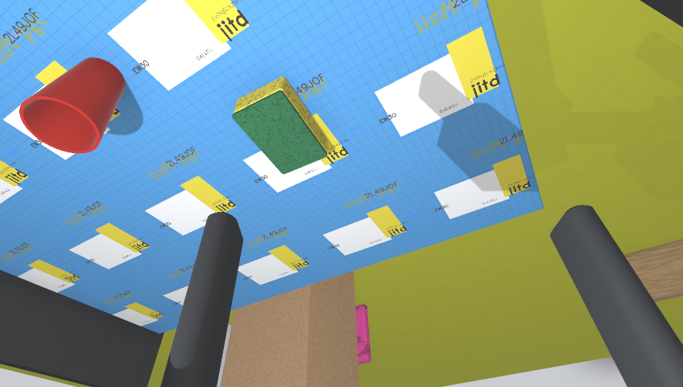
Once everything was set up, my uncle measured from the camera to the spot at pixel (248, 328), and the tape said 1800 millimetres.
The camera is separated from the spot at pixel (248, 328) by 1800 millimetres.
